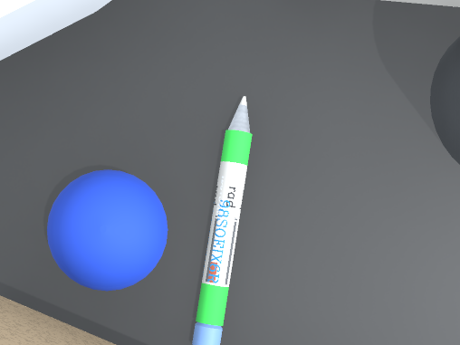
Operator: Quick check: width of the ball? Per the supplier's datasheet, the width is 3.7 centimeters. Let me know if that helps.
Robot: The physical width of the ball comes out to 3.7 centimeters.
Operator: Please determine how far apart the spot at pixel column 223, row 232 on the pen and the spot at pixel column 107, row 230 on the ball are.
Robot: Measured in 3D, the distance from the spot at pixel column 223, row 232 on the pen to the spot at pixel column 107, row 230 on the ball is 4.7 centimeters.
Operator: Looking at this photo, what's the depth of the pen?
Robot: Relative to the camera, the pen sits at a depth of 25.4 centimeters.
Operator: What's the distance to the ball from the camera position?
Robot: Measured from the camera, the ball is 22.4 centimeters away.
